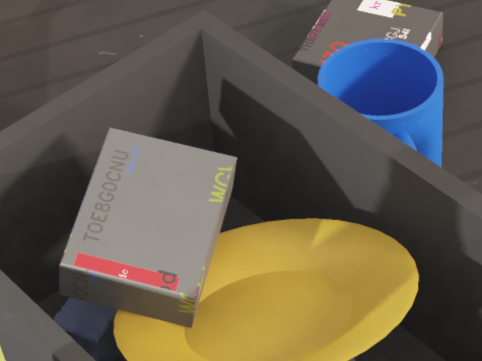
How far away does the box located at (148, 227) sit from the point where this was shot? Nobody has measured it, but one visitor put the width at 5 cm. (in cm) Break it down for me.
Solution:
True size ≈ 6.6 cm
Endpoints: (81, 206), (215, 245)
Apparent size = sqrt((215 - 81)^2 + (245 - 206)^2) = 140 px
Focal length ≈ 1570 px
Distance from the camera = focal length * true size / apparent size = 1570 * 6.6 / 140 = 74.0 cm
